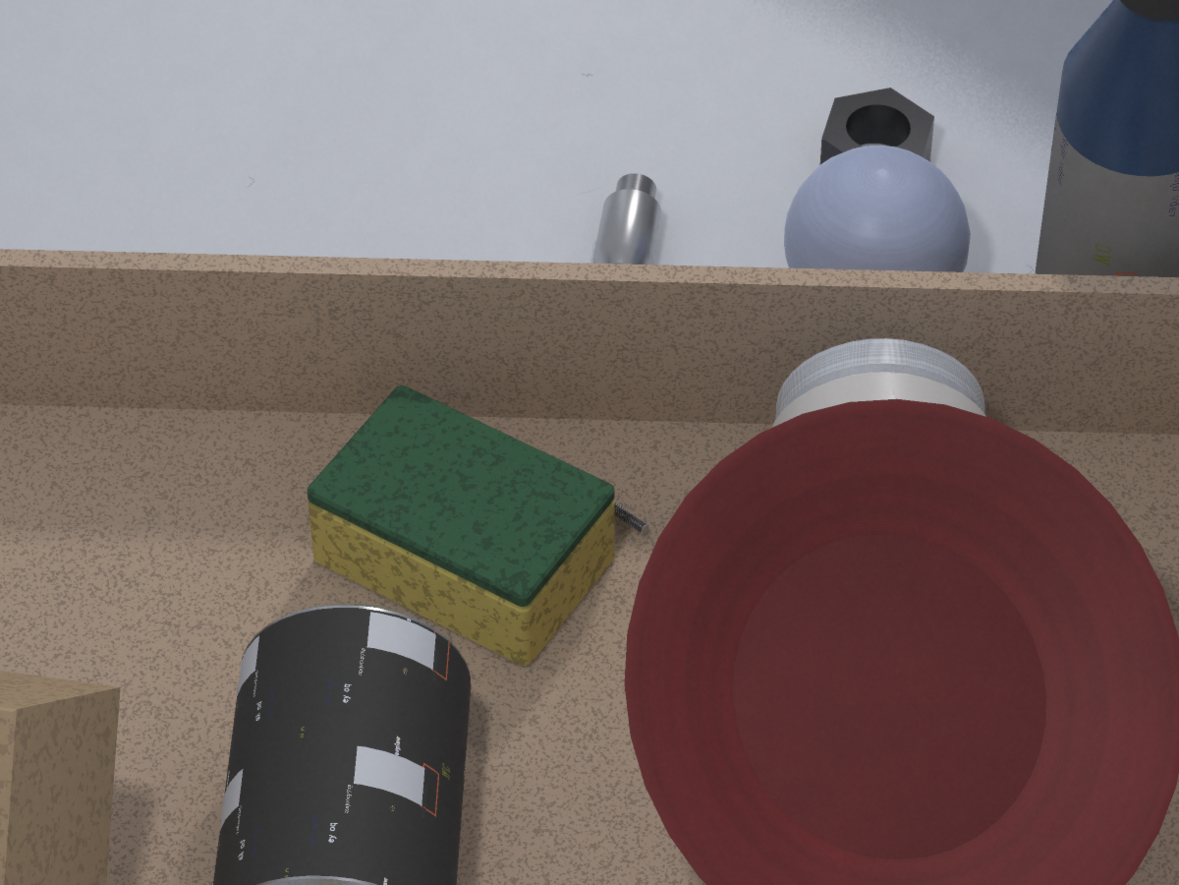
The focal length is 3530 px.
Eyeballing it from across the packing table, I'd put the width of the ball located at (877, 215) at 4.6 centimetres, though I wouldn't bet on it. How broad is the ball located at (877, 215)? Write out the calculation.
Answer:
Distance: about 125.3 cm
Edge pixels: (790, 205), (964, 210)
Apparent size = sqrt((964 - 790)^2 + (210 - 205)^2) = 174 px
Actual size = distance * apparent size / focal length = 125.3 * 174 / 3530 = 6.2 cm
